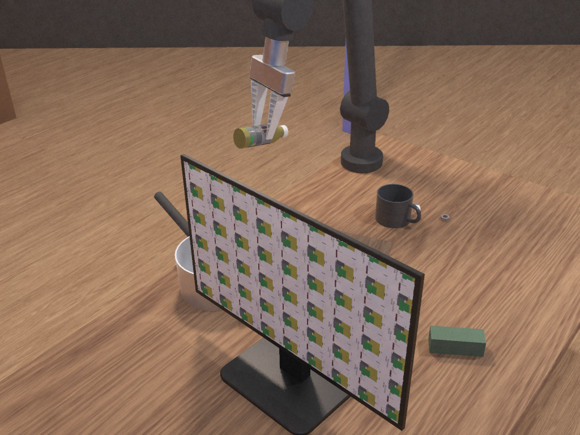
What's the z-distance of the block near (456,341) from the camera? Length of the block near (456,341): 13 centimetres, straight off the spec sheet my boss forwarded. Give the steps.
True size = 13.0 cm (as stated)
Opposite edges: (428, 338), (485, 343)
Apparent size = sqrt((485 - 428)**2 + (343 - 338)**2) = 57 px
Focal length ~ 670 px
Depth = focal length * true size / apparent size = 670 * 13.0 / 57 = 152.8 cm
